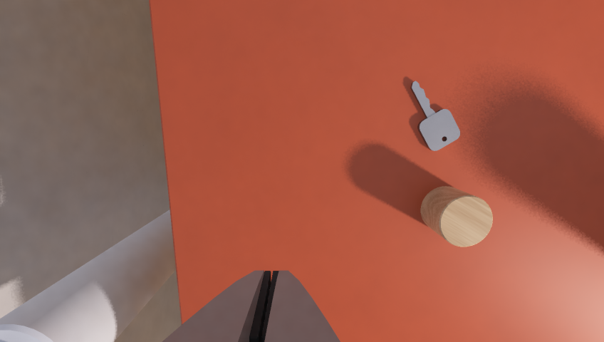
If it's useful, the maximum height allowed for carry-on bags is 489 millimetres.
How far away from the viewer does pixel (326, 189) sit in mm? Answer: 231 millimetres
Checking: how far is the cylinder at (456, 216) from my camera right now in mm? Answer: 201 millimetres
